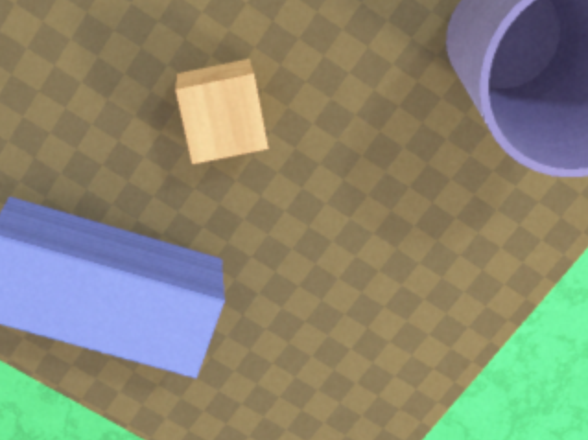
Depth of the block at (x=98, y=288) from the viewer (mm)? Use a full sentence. The camera is separated from the block at (x=98, y=288) by 401 millimetres.
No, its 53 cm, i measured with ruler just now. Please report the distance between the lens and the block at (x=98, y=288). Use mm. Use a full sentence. Seen from the camera, the block at (x=98, y=288) lies at a depth of 530 millimetres.
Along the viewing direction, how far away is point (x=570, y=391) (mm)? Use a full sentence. The distance from the camera to point (x=570, y=391) is 1753 millimetres.
